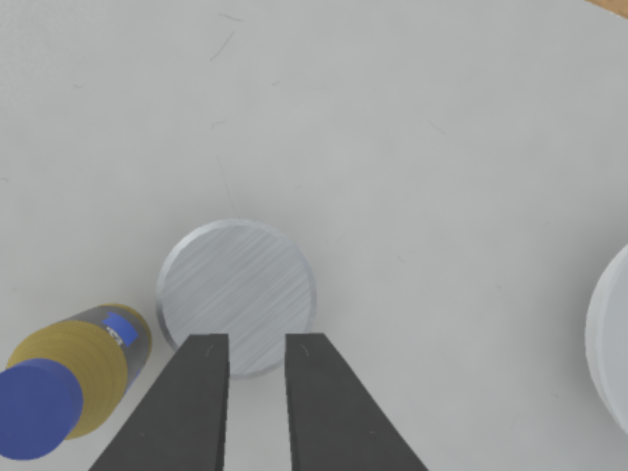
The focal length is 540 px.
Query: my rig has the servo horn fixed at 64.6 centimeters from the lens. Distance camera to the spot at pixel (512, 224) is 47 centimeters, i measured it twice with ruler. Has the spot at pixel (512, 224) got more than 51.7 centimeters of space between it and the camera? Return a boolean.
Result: false
